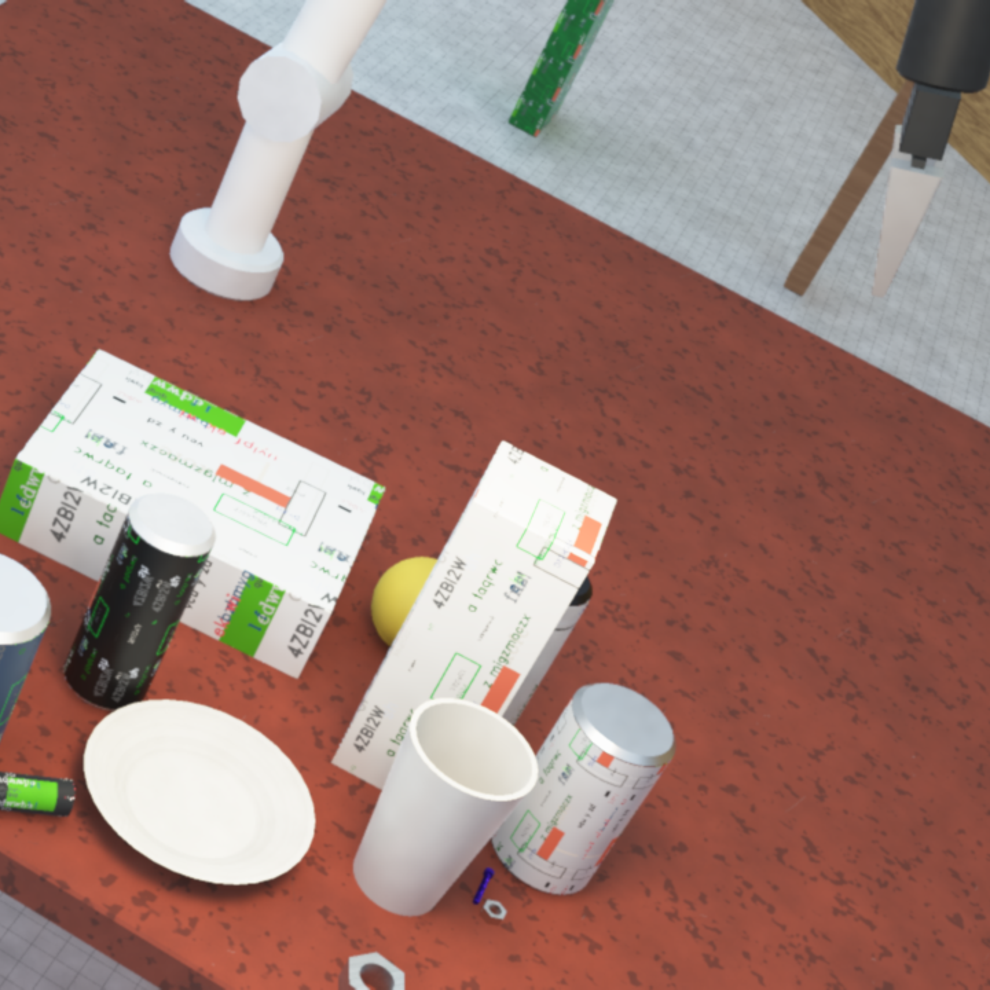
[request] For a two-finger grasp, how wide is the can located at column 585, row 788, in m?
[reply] 0.064 m.
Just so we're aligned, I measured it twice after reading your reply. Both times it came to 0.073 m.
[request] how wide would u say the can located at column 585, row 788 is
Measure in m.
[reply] 0.073 m.
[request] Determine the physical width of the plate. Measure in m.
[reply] 0.159 m.
